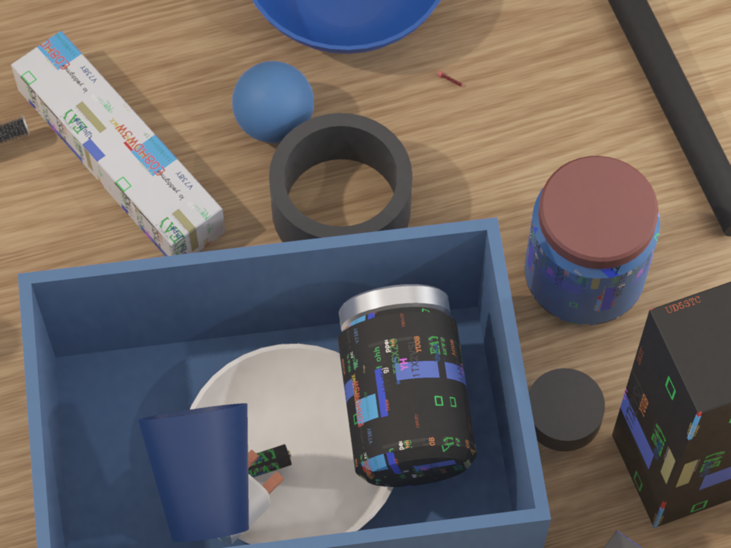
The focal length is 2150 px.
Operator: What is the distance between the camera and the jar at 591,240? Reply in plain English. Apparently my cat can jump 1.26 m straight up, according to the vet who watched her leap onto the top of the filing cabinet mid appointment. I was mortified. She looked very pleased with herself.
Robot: 1.36 m from the camera.
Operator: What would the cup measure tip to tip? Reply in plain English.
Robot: That's around 0.08 m.
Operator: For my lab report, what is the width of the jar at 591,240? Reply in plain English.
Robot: 0.08 m wide.
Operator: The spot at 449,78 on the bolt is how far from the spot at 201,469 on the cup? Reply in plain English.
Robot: Just about 0.39 m.
